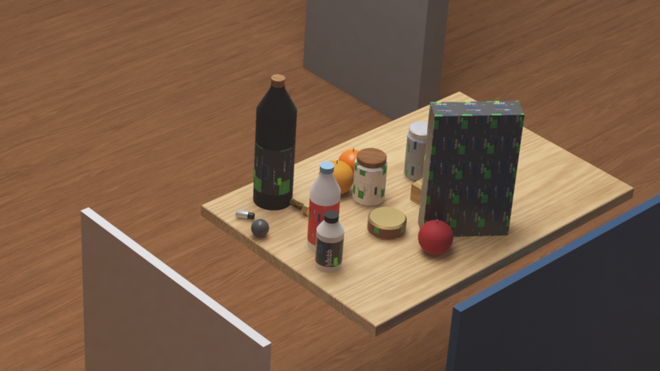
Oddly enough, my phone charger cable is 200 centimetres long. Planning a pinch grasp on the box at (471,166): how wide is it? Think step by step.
Distance ≈ 363.0 cm
Endpoints: (423, 162), (516, 172)
Span in pixels = √((516 - 423)² + (172 - 162)²) = 94 px
Focal length ≈ 1710 px
Actual span = distance · span in pixels / focal length = 363.0 · 94 / 1710 = 20.0 cm
